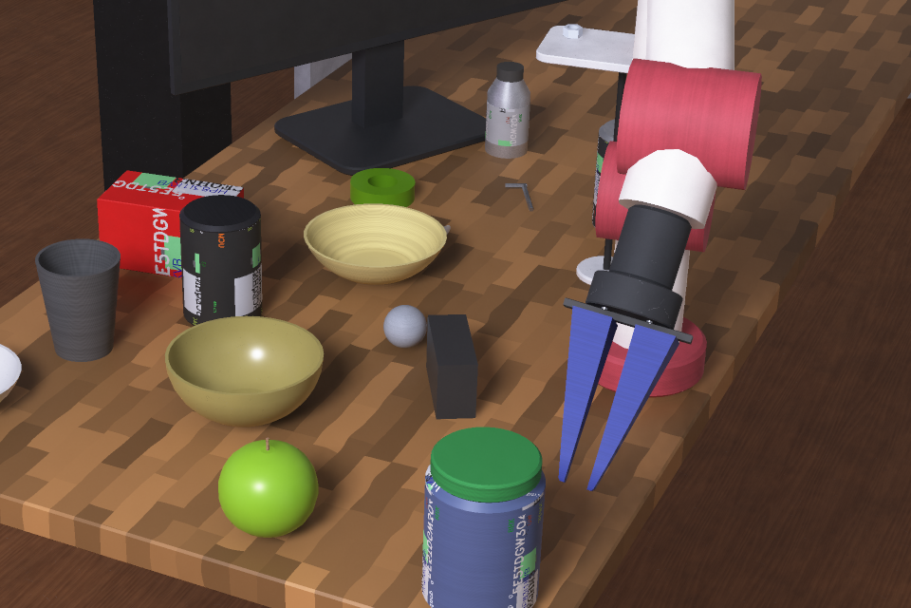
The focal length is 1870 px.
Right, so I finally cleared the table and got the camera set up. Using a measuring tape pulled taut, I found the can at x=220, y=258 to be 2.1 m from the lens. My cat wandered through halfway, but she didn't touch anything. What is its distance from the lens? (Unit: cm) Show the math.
Distance from the camera ≈ 210.0 cm (your figure)
No estimate is needed, so the answer is 210.0 cm.
